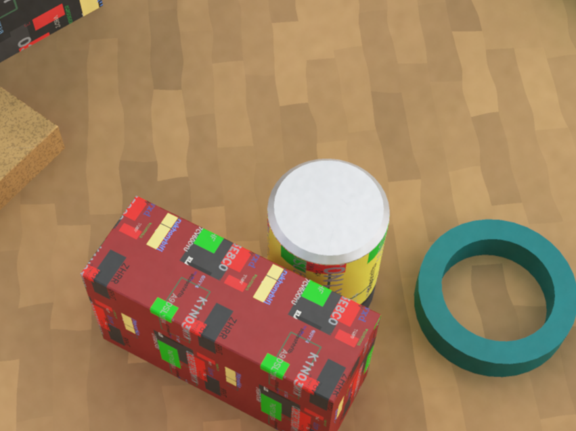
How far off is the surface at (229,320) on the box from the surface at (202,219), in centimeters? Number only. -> 16
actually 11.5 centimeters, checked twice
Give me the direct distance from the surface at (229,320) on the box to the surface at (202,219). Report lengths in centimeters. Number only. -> 11.5
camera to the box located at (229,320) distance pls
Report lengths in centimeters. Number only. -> 42.5
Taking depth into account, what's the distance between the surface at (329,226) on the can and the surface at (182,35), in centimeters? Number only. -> 20.1
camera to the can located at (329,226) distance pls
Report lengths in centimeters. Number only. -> 43.9
